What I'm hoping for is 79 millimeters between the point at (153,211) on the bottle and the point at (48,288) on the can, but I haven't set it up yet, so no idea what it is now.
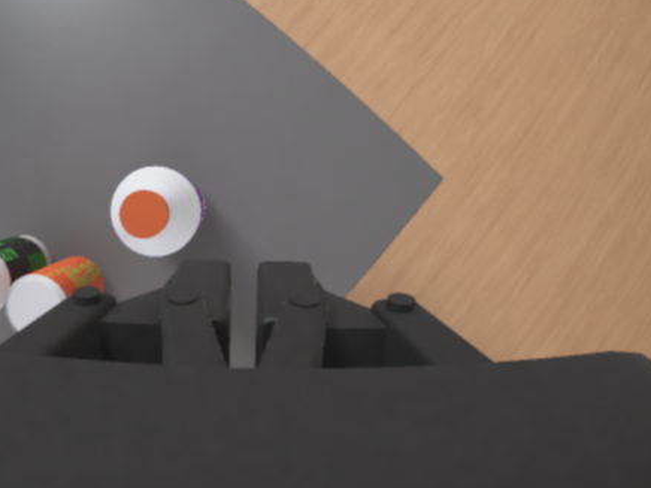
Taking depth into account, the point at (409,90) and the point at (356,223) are 729 millimeters apart.
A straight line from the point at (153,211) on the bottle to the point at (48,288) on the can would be 125 millimeters long.
